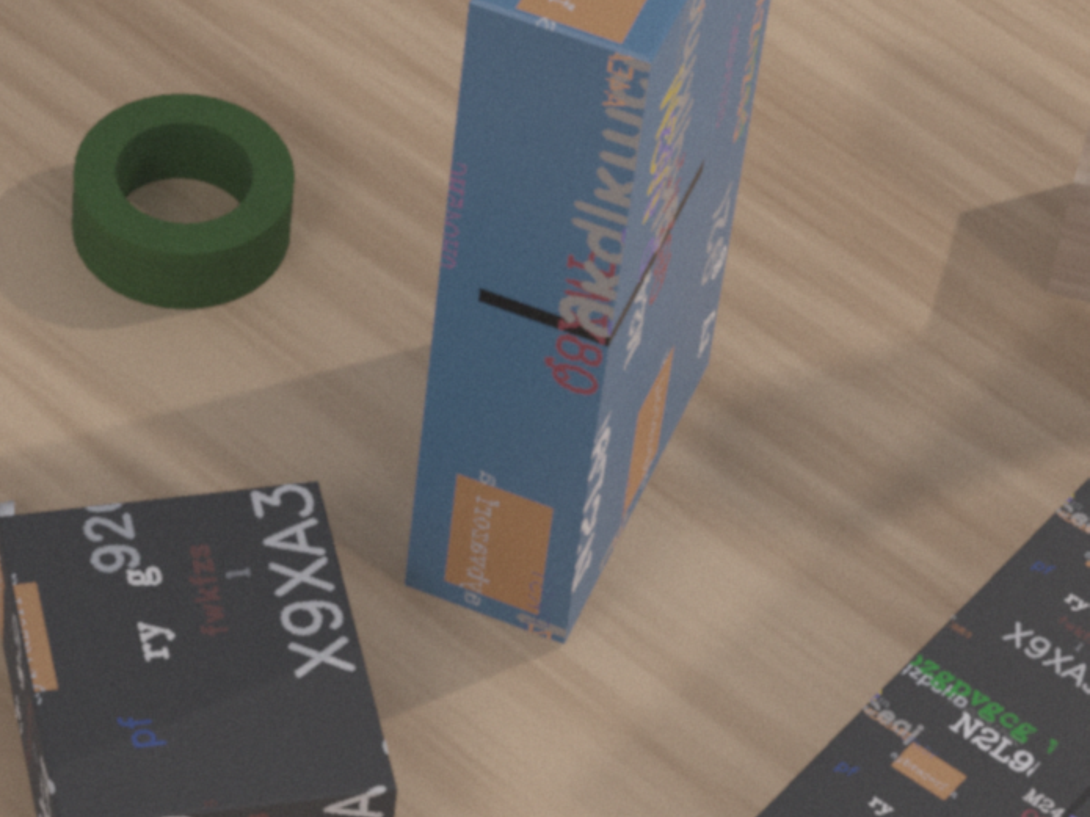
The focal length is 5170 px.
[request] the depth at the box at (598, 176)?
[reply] 1.021 metres
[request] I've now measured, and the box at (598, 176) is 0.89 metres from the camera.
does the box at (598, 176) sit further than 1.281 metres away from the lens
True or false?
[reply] false
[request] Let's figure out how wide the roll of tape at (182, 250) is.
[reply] 0.044 metres
